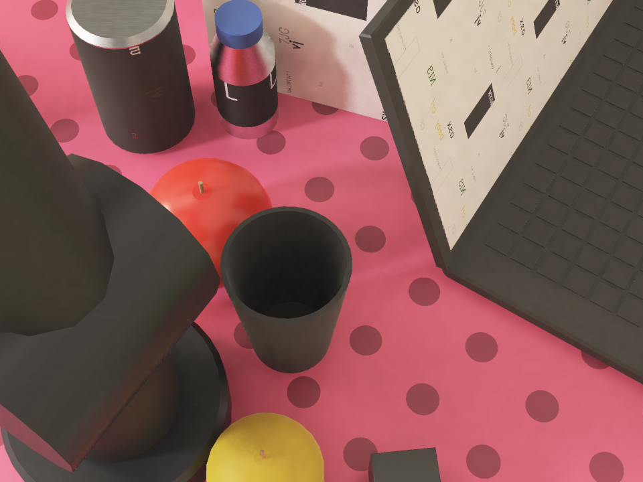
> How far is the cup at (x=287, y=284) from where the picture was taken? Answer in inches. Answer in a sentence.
It's 23.7 inches away.
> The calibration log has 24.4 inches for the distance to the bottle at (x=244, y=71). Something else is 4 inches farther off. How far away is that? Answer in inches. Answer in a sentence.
That would be 28.4 inches.
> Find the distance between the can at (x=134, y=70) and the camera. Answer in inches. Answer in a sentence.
The camera is 23.4 inches from the can at (x=134, y=70).
